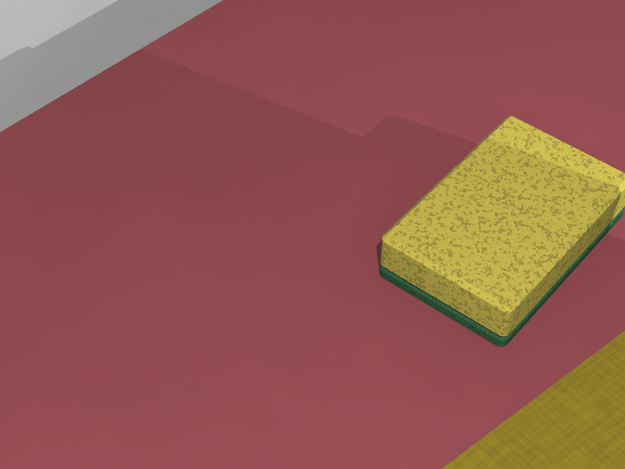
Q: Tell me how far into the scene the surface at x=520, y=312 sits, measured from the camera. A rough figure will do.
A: 0.57m
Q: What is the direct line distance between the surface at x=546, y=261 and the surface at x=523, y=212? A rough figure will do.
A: 0.03m
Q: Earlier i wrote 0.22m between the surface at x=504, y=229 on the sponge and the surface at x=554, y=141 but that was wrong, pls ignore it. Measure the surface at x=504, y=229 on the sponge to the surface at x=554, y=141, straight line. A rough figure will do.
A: 0.06m
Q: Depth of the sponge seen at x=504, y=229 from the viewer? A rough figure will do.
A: 0.58m
